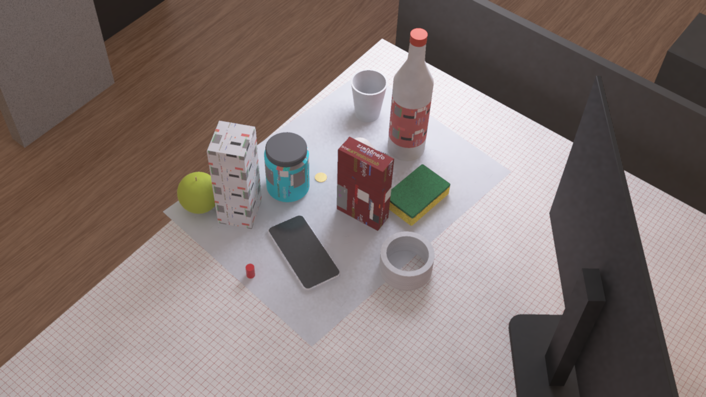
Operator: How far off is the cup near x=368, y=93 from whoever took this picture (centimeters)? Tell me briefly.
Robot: 173.6 centimeters, roughly.
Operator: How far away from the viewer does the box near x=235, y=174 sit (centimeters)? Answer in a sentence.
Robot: I'd estimate 151.6 centimeters.
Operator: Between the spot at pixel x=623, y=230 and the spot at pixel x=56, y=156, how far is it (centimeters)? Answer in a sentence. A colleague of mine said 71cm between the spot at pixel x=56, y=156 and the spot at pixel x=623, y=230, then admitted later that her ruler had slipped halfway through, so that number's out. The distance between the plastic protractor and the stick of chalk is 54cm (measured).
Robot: They're about 221.2 centimeters apart.
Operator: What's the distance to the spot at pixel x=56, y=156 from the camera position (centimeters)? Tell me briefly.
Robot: 291.1 centimeters or so.
